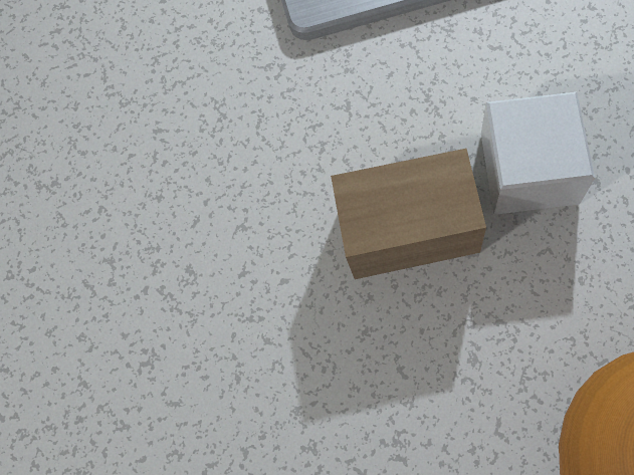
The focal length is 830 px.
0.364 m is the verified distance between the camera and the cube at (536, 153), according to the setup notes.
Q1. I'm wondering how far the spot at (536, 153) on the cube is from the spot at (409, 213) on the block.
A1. Approximately 0.062 m

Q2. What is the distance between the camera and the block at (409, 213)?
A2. Approximately 0.35 m

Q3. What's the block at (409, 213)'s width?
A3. Approximately 0.059 m

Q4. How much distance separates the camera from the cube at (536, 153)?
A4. 0.364 m

